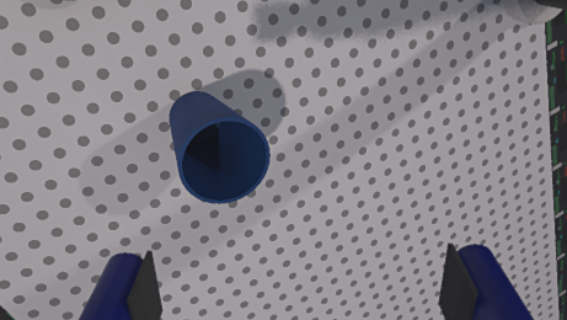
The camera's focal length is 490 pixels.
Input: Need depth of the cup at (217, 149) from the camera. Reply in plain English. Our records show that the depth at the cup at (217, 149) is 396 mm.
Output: Measured from the camera, the cup at (217, 149) is 396 mm away.
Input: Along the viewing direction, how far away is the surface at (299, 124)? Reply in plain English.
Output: The camera sees the surface at (299, 124) at a depth of 445 mm.
